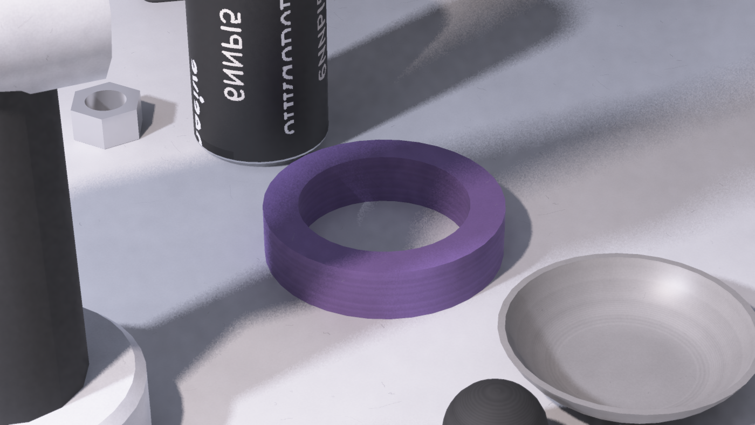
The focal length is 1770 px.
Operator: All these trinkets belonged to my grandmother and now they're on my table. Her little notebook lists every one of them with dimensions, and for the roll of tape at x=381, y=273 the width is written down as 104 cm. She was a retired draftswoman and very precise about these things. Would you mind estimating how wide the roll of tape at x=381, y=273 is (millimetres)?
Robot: About 104mm, going by the photo. Is 104 cm a typo?
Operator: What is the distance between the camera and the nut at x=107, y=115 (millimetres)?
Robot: 857mm
